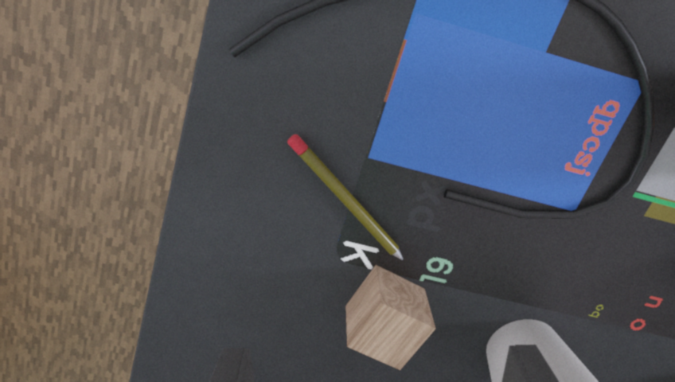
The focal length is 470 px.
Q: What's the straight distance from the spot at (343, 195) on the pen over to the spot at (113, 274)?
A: Looks like 1354 mm.
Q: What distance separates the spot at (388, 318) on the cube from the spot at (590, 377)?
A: I get 144 mm.
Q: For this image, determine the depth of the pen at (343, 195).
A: Roughly 327 mm from the viewpoint.
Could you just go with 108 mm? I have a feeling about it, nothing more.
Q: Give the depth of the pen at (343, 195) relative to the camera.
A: 327 mm, roughly.
